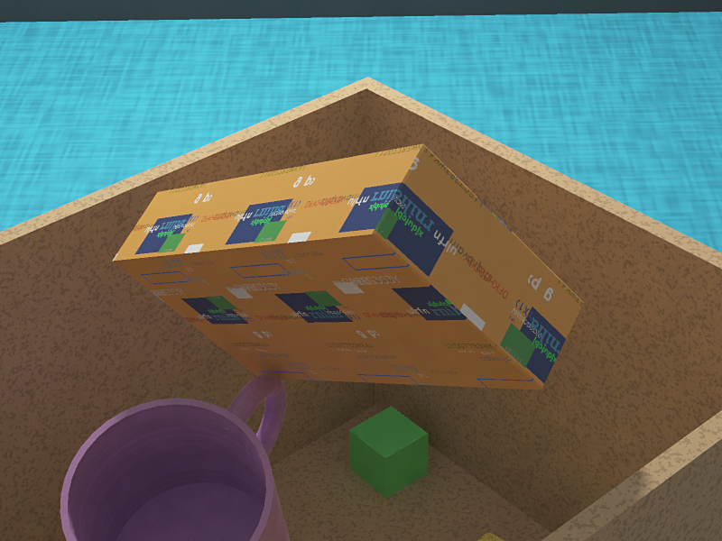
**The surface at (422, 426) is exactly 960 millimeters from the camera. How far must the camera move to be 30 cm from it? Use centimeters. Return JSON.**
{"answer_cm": 66}

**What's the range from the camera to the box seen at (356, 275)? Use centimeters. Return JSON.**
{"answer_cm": 56.7}

